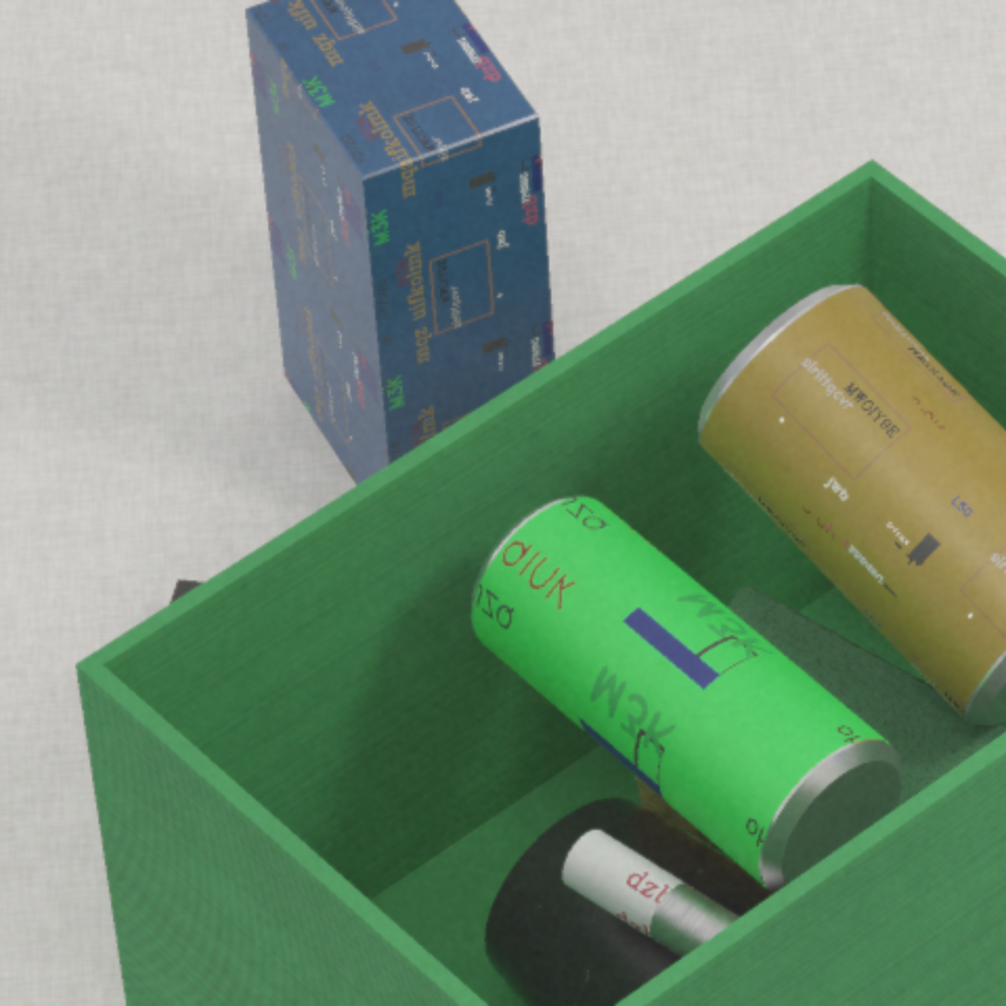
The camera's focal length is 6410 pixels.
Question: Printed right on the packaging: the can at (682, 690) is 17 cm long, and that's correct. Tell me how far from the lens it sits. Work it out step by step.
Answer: Actual size = 17.0 cm (given)
Opposite edges: (503, 535), (853, 838)
Size in the image = sqrt((853 - 503)**2 + (838 - 535)**2) = 463 px
Depth = focal length * actual size / size in the image = 6410 * 17.0 / 463 = 235.4 cm
